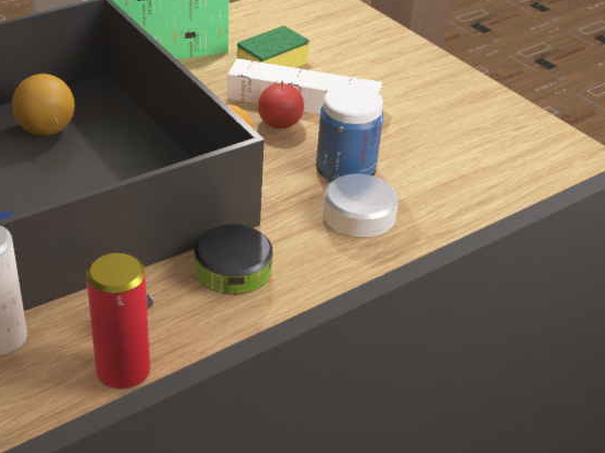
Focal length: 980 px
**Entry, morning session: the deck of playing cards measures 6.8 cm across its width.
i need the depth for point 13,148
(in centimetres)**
122.5

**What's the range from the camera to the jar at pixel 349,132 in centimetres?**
115.5

